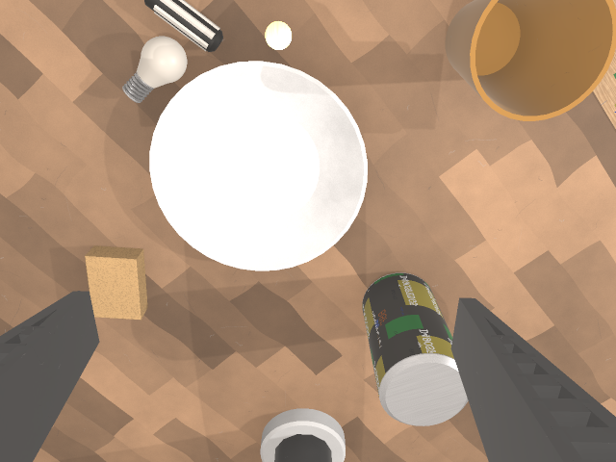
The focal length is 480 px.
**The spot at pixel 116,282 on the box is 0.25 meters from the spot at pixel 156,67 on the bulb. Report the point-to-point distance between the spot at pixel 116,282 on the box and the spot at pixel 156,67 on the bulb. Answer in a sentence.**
Measured point to point, the spot at pixel 116,282 on the box and the spot at pixel 156,67 on the bulb are 0.25 meters apart.

